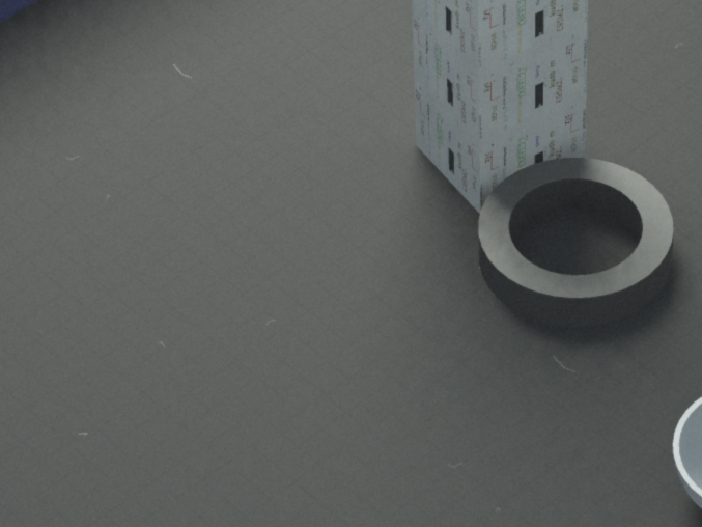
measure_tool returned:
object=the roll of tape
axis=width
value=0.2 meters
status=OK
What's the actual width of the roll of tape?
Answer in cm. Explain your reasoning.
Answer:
Physical size = 20.0 cm (from the question)
No estimate is needed, so the answer is 20.0 cm.
